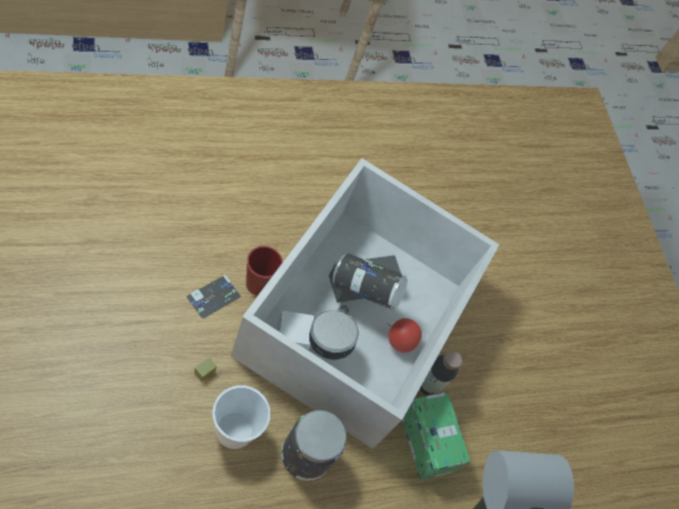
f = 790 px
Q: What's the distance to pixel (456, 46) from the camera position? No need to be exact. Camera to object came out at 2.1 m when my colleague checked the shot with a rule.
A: The camera is separated from pixel (456, 46) by 2.1 m.
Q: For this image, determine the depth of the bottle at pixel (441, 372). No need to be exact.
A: Measured from the camera, the bottle at pixel (441, 372) is 1 m away.
